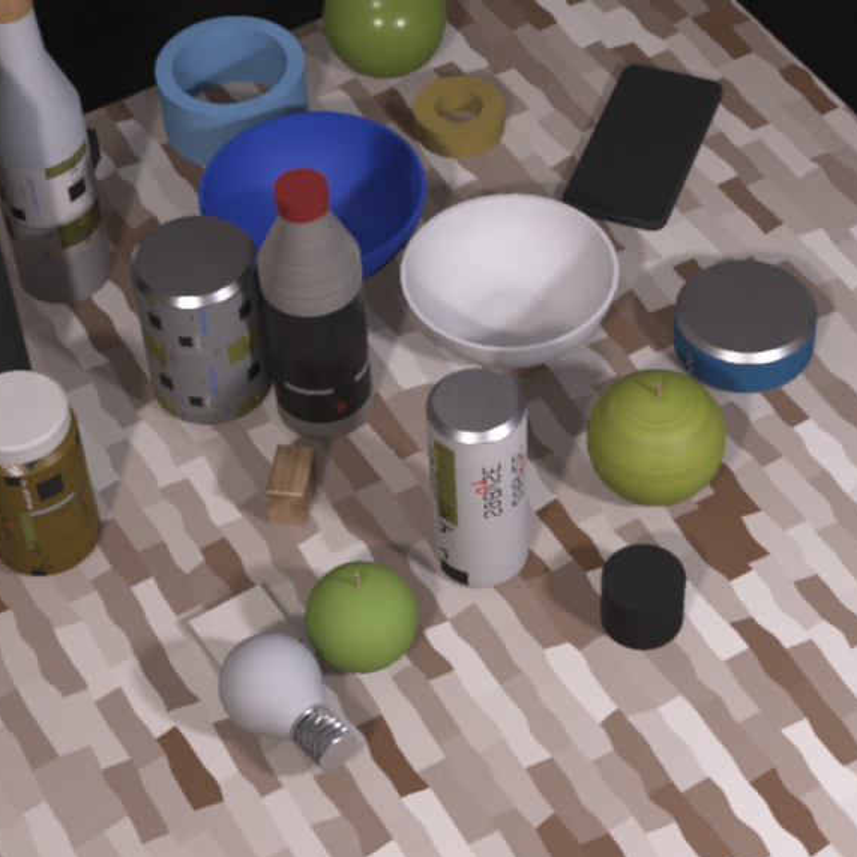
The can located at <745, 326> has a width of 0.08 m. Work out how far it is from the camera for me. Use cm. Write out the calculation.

True span = 8.0 cm, as given
Edge pixels: (674, 326), (815, 326)
Apparent span = 815 - 674 = 141 px
Focal length ≈ 2410 px
Distance from the camera = focal length × true span / apparent span = 2410 × 8.0 / 141 = 136.7 cm
